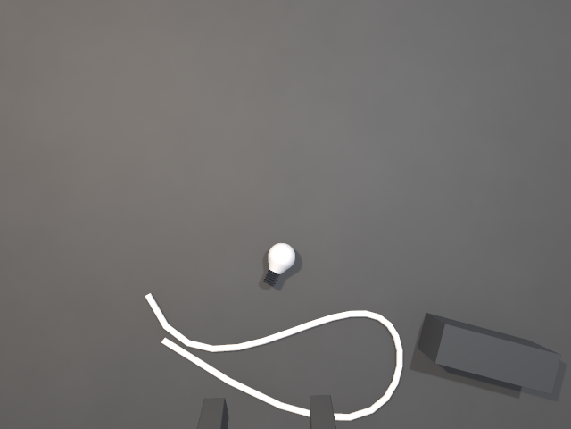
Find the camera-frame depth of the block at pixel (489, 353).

Around 39.5 centimetres.

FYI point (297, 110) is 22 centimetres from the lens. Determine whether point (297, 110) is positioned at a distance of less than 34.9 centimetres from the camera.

Yes.

